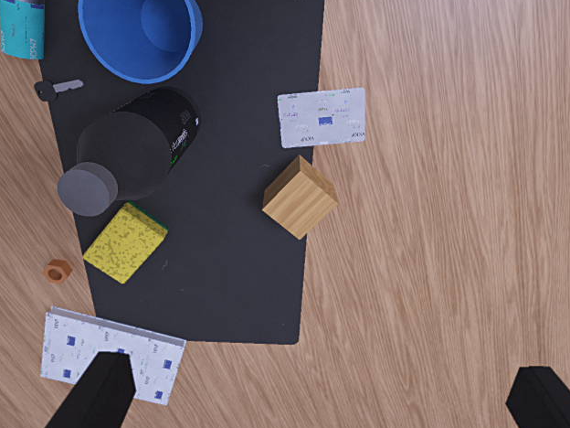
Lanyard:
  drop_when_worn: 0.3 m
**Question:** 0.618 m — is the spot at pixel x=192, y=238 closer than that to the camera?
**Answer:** Yep.

